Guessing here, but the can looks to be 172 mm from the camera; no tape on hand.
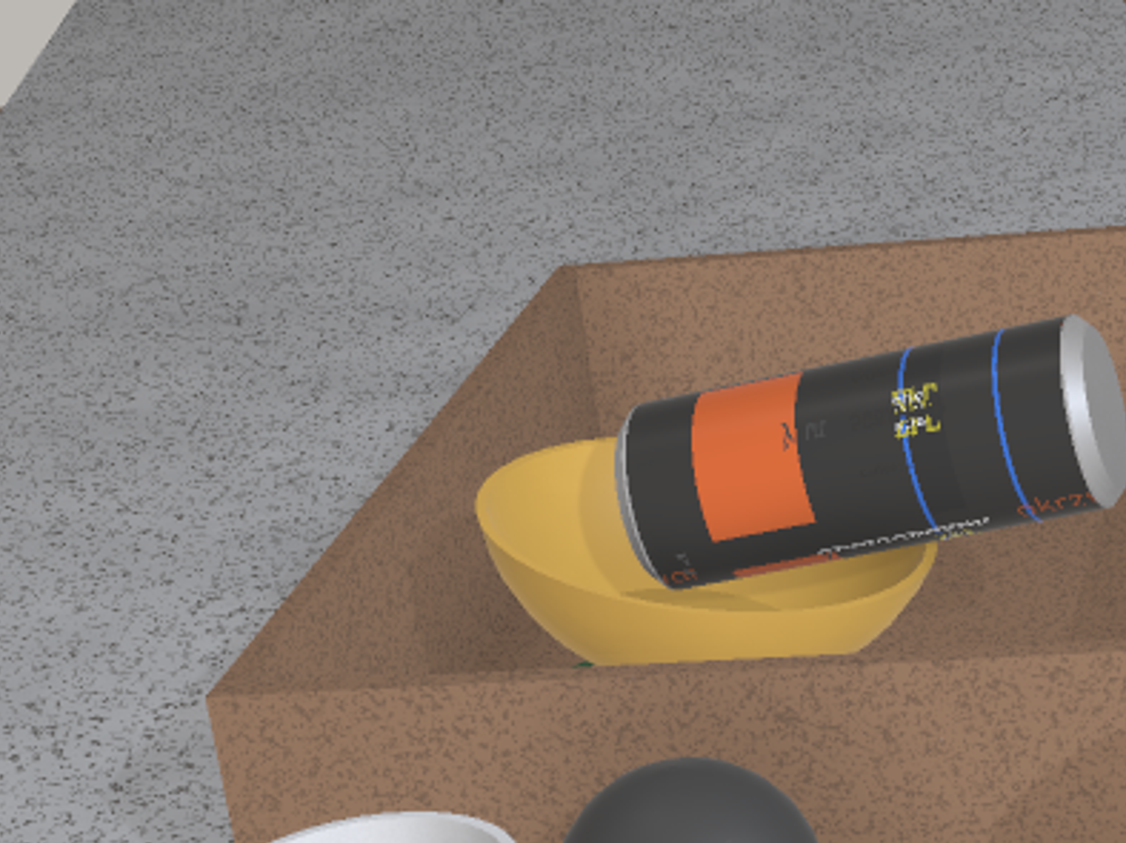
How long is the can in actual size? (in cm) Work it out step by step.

Depth ≈ 101.3 cm
Endpoints: (622, 505), (1121, 405)
Apparent span = √((1121 - 622)² + (505 - 405)²) = 509 px
Focal length ≈ 3730 px
True span = depth × apparent span / focal length = 101.3 × 509 / 3730 = 13.8 cm
